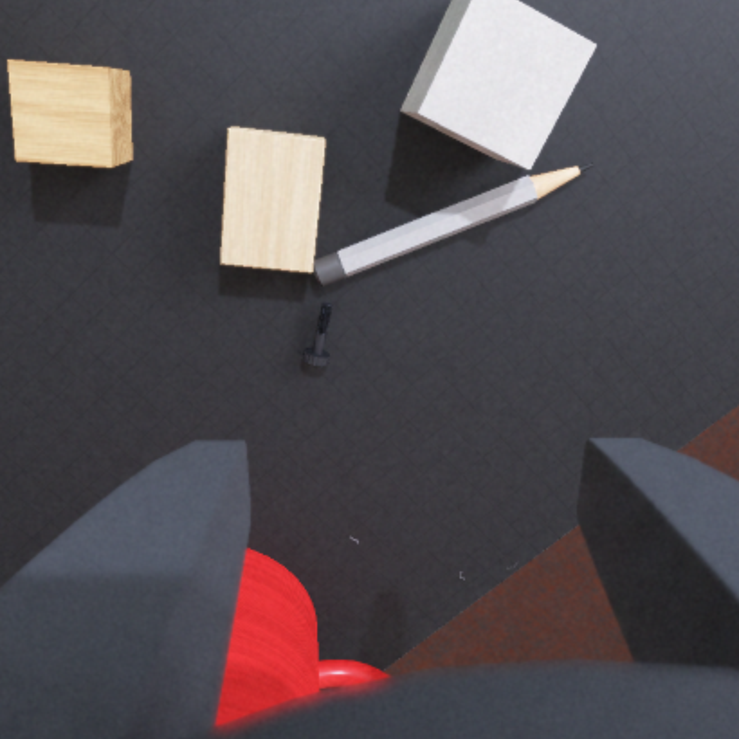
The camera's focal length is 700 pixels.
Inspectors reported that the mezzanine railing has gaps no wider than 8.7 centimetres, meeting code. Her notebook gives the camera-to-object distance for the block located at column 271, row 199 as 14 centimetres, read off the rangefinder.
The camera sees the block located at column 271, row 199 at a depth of 14 centimetres.
